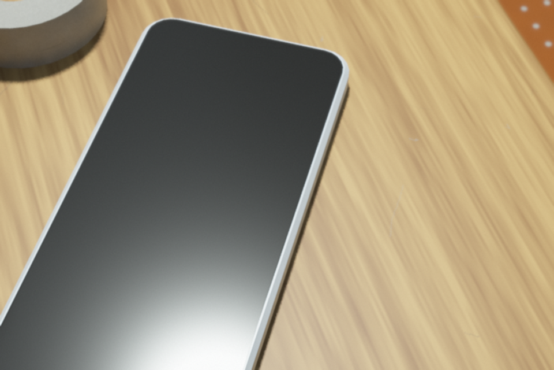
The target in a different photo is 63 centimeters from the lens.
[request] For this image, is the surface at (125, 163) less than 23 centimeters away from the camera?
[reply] No.
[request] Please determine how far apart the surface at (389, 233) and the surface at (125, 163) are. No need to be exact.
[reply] 8 centimeters.
